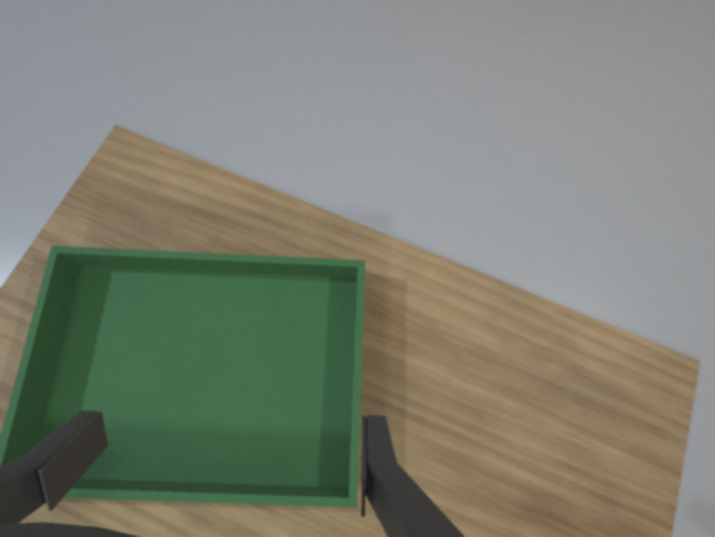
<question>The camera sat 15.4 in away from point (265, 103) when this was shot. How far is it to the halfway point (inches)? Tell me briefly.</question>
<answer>It works out to 7.7 in.</answer>
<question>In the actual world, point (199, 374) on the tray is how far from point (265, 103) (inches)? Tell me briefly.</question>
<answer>Straight line: 9.8 in.</answer>
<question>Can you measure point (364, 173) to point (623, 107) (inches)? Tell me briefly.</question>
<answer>Straight line: 10.4 in.</answer>
